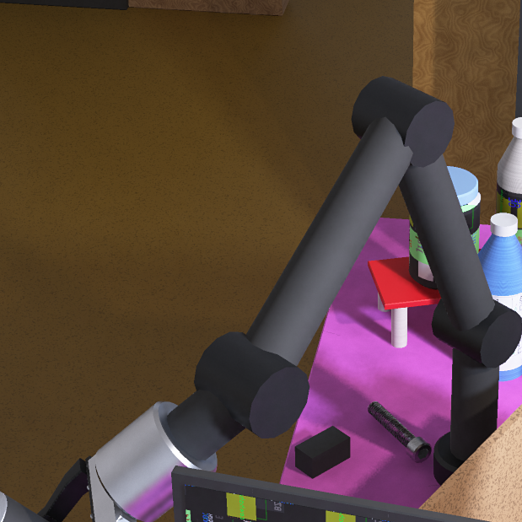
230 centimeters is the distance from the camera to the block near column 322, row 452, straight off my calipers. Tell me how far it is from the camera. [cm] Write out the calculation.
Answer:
Depth ≈ 230.0 cm (from the question)
No estimate is needed, so the answer is 230.0 cm.
